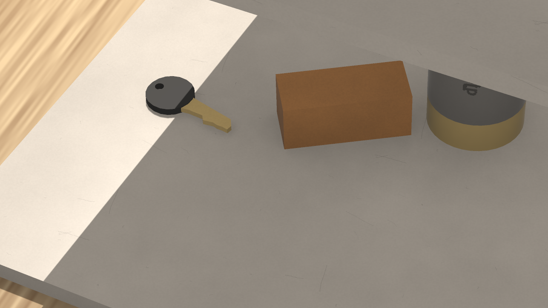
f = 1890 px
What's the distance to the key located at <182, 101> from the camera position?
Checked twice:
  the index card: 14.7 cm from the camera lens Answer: about 82.5 cm
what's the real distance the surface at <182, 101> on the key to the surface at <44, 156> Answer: about 6.6 cm
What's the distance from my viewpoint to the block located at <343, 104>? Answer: about 79.3 cm
